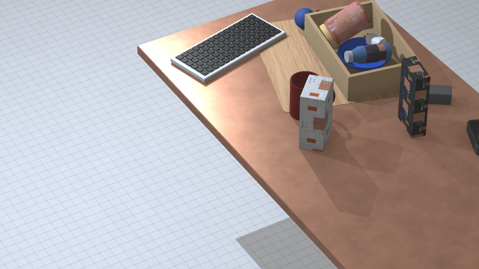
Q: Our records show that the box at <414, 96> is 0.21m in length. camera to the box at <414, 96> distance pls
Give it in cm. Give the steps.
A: Real size = 21.0 cm, as given
Edge pixels: (411, 137), (416, 57)
Size in the image = sqrt((416 - 411)^2 + (137 - 57)^2) = 80 px
Focal length ≈ 1680 px
Depth = focal length * real size / size in the image = 1680 * 21.0 / 80 = 441.0 cm
